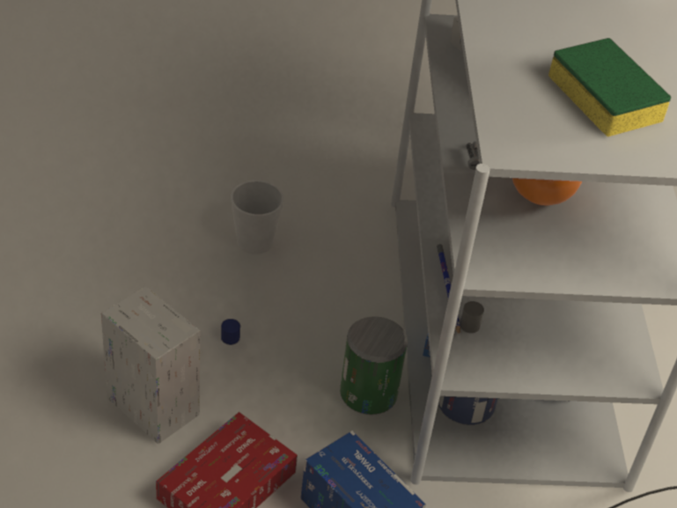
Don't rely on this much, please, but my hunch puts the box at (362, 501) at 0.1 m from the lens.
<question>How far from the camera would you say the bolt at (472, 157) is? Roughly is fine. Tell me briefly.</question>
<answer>Roughly 1.4 m from the viewpoint.</answer>
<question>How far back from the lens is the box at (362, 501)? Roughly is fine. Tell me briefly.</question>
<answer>The depth is 1.4 m.</answer>
